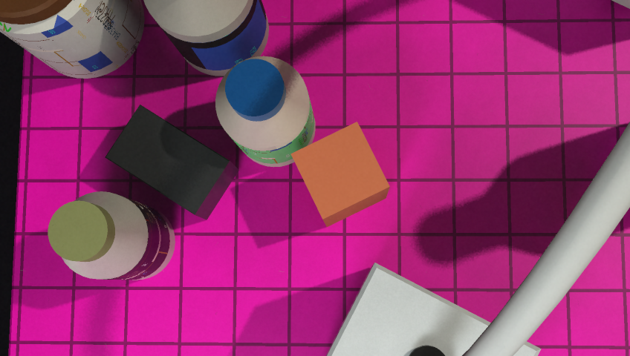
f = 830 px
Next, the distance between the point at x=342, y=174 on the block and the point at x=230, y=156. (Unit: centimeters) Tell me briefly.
The distance is about 10 cm.
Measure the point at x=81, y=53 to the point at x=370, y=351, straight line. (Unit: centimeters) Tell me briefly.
It's about 24 cm.
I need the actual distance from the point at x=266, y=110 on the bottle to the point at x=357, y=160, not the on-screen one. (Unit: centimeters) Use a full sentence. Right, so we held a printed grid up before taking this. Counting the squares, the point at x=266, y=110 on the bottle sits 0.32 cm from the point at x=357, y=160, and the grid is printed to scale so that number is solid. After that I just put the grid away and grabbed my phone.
Roughly 7 cm. The 0.32 cm figure must have the wrong number or unit.
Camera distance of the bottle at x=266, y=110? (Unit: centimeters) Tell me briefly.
It's roughly 42 cm from the lens.
